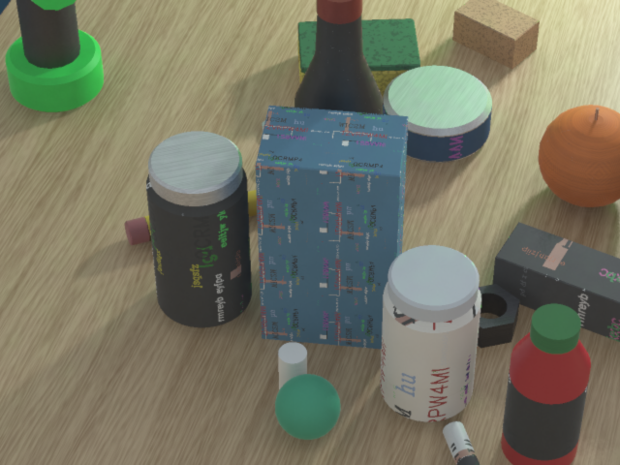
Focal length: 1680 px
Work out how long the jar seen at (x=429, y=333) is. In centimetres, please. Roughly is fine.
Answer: 12 cm.
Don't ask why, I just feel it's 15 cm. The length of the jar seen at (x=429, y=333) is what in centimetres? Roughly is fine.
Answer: 12 cm.
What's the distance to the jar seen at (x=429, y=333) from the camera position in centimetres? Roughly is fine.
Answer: 105 cm.
